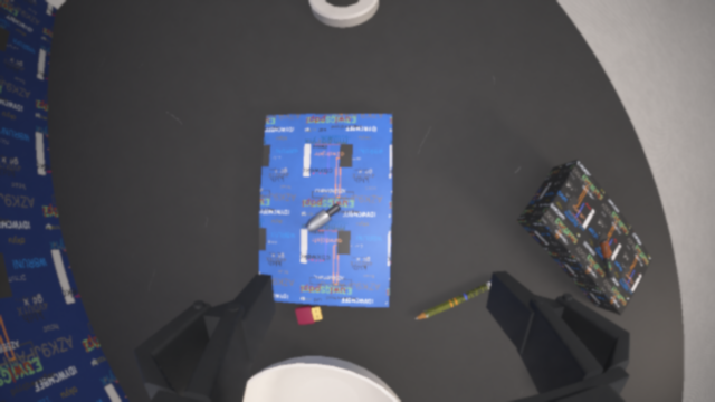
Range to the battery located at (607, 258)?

Somewhere near 24.7 centimeters.

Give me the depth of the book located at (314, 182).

31.9 centimeters, roughly.

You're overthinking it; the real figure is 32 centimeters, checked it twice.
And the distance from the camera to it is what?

Based on your figure, 32 centimeters.

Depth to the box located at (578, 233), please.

The camera is 26 centimeters from the box located at (578, 233).

